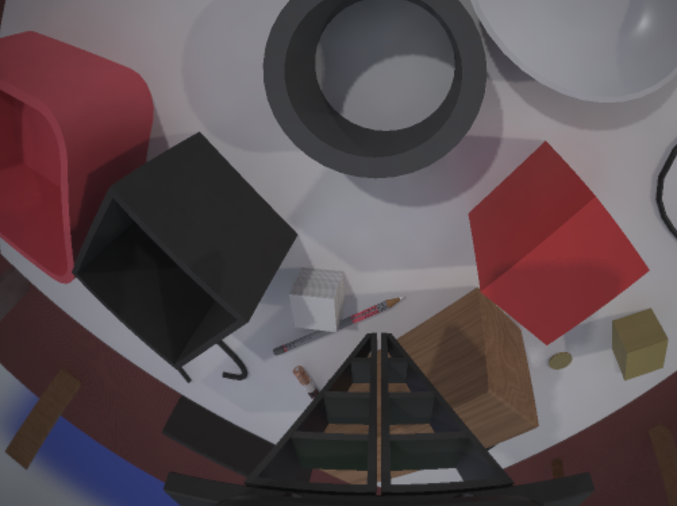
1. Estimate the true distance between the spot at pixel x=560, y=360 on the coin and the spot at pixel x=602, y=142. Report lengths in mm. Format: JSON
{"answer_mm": 187}
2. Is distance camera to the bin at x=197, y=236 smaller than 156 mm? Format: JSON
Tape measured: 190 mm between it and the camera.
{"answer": false}
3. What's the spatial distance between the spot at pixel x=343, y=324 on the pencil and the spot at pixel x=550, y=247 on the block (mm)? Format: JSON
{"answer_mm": 182}
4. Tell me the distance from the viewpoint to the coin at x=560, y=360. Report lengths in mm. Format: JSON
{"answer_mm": 272}
